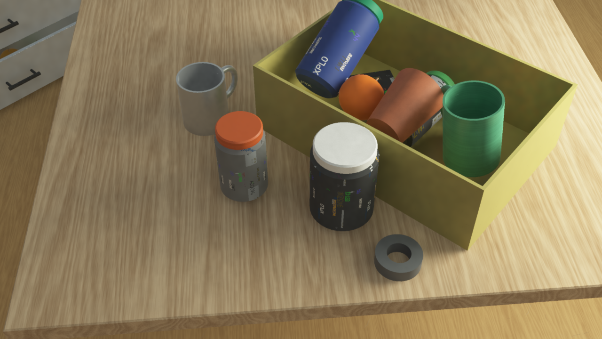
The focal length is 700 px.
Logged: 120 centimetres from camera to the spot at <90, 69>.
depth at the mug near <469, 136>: 90 centimetres
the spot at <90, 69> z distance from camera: 120 centimetres
